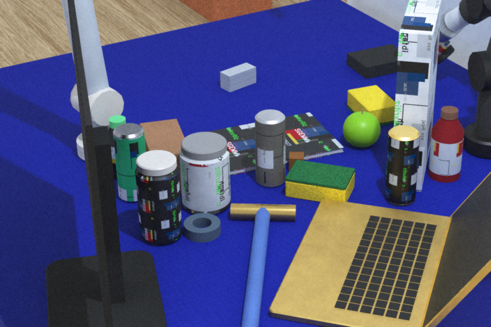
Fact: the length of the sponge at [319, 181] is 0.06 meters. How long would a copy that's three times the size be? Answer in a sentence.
It works out to 0.18 meters.
